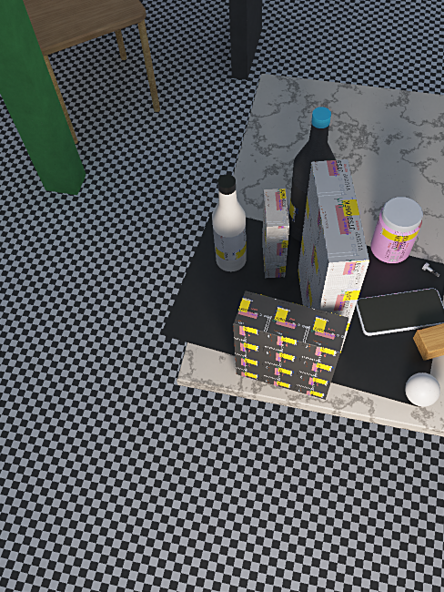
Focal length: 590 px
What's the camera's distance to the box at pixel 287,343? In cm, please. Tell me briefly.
About 88.5 centimetres from the camera.
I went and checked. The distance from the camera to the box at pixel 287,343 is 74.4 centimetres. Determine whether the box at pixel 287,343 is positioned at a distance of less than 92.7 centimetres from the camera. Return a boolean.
true
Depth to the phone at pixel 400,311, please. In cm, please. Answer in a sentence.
It's 92.2 centimetres away.
